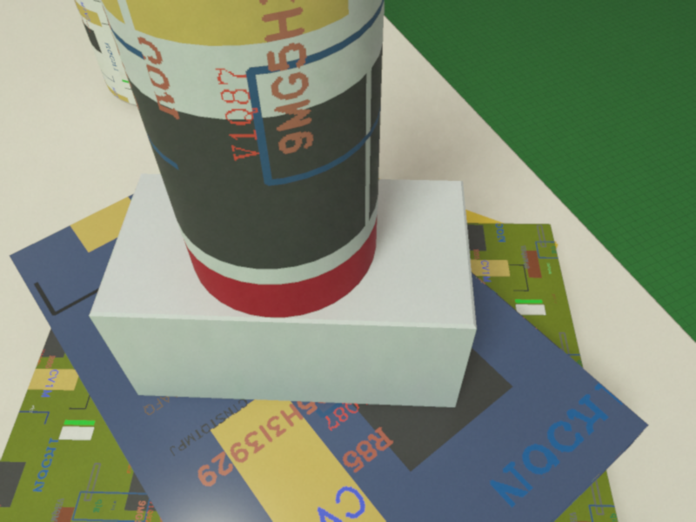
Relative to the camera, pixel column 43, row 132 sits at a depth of 13.8 in.
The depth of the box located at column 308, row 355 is 6.9 in.
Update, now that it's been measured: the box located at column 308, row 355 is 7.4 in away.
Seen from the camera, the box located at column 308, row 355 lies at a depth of 7.4 in.
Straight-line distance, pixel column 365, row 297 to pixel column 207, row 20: 3.7 in.
